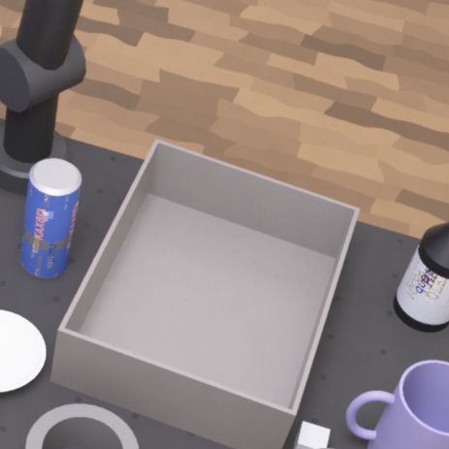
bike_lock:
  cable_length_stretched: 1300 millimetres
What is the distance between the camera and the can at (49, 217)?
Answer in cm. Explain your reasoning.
Real span ≈ 5.0 cm
Endpoints: (25, 215), (74, 221)
Apparent span = √((74 - 25)² + (221 - 215)²) = 49 px
Focal length ≈ 1220 px
Depth = focal length · real span / apparent span = 1220 · 5.0 / 49 = 124.5 cm
